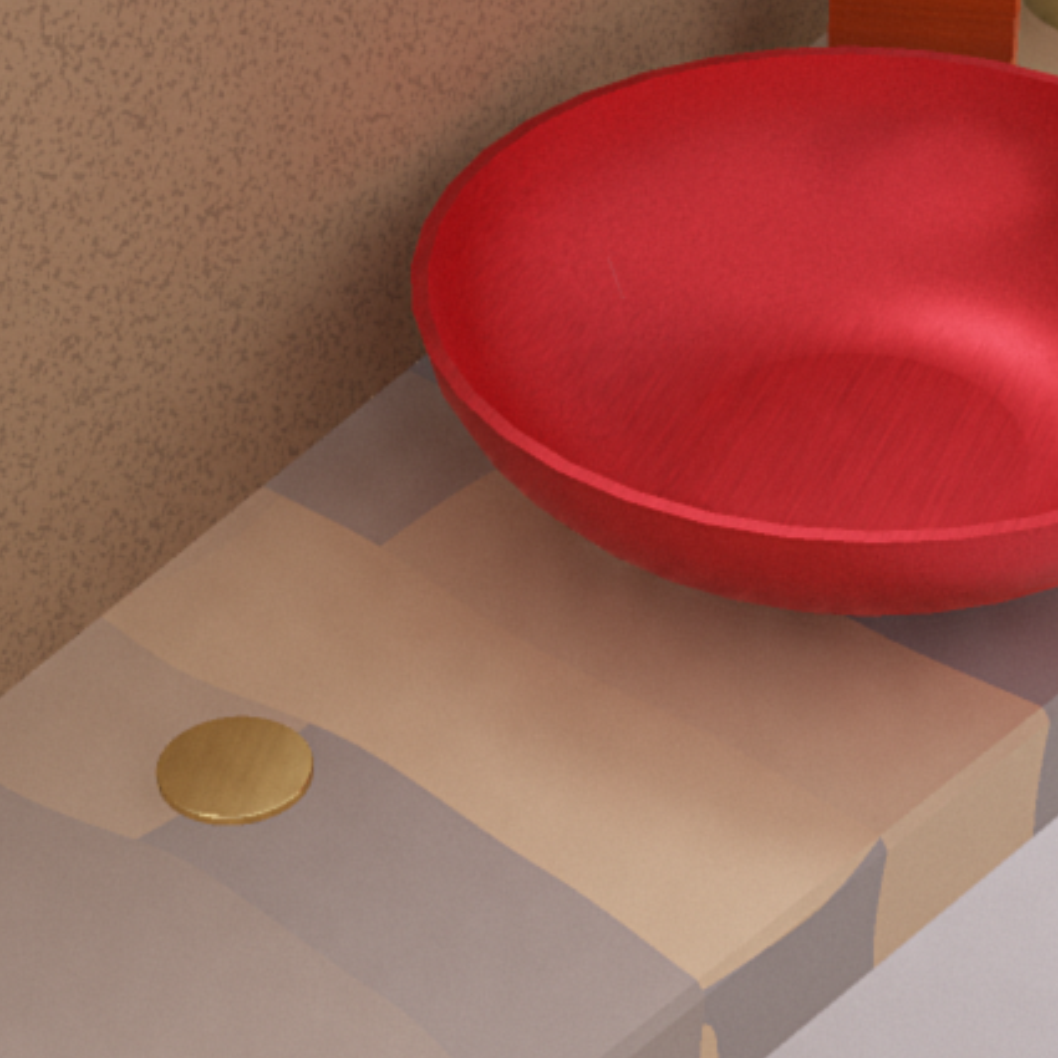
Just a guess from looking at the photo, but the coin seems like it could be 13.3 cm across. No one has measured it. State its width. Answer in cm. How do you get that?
Depth ≈ 63.4 cm
Endpoints: (158, 771), (312, 771)
Apparent size = 312 − 158 = 154 px
Focal length ≈ 3850 px
Actual size = depth × apparent size ÷ focal length = 63.4 × 154 ÷ 3850 = 2.5 cm
